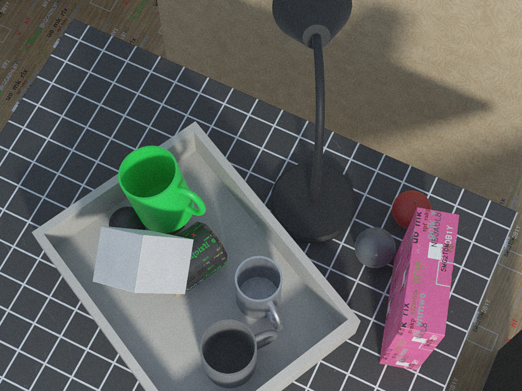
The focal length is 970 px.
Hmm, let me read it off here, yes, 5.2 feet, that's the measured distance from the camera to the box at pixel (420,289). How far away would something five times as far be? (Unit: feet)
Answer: 26
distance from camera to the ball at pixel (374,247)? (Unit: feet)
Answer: 6
